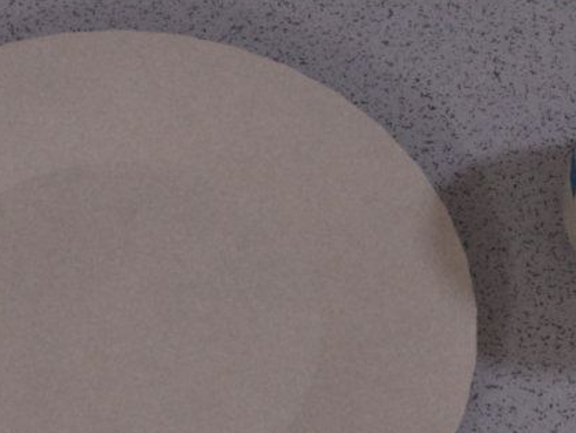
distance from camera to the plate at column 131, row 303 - 0.741 m
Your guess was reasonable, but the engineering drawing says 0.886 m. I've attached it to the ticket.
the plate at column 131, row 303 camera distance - 0.886 m
